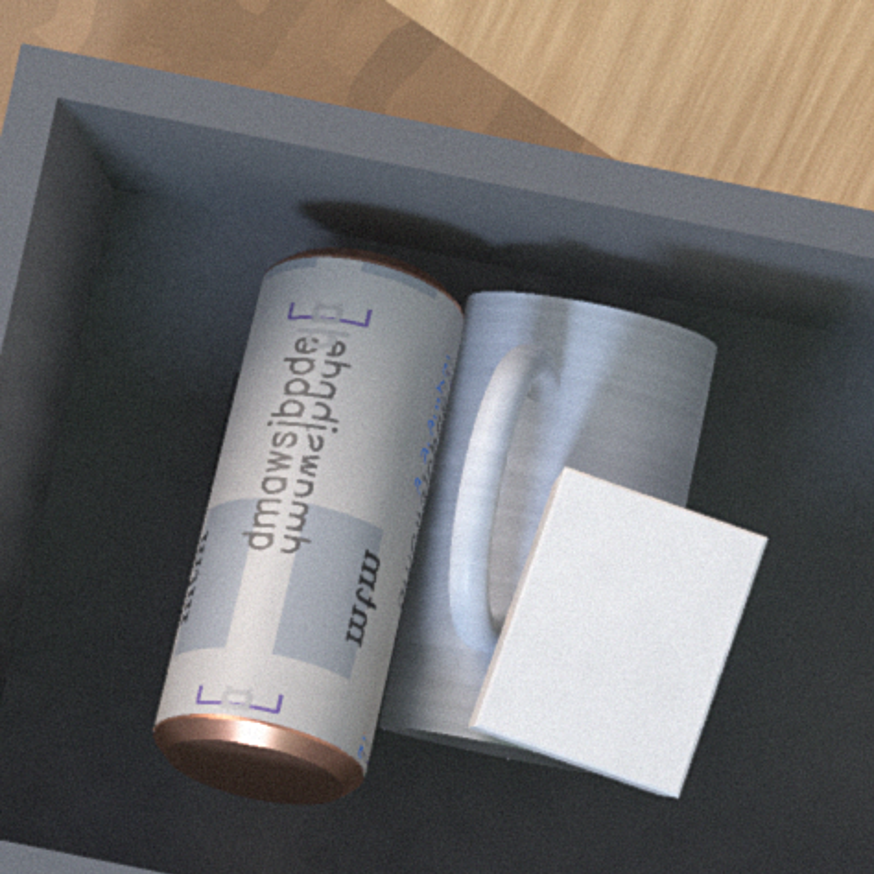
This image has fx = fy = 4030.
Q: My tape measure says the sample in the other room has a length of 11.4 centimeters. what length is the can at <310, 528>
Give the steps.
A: Distance ≈ 101.2 cm
Edge pixels: (249, 797), (370, 254)
Apparent size = √((370 - 249)² + (797 - 254)²) = 556 px
Physical size = distance × apparent size / focal length = 101.2 × 556 / 4030 = 14.0 cm
